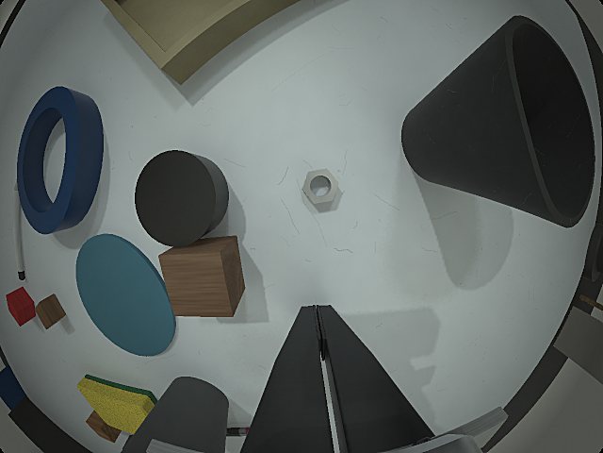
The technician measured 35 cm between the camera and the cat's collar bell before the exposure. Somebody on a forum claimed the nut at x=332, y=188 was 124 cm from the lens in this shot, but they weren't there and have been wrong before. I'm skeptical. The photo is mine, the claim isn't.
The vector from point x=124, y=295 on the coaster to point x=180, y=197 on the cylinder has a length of 9.5 cm.
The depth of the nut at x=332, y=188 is 11.3 cm.
